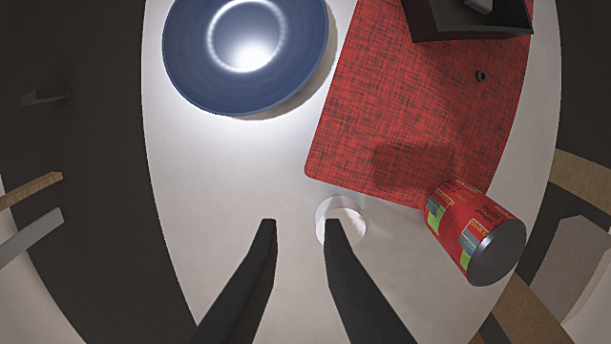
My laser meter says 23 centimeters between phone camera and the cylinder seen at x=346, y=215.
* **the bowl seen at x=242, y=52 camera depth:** 21 centimeters
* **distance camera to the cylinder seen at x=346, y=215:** 23 centimeters
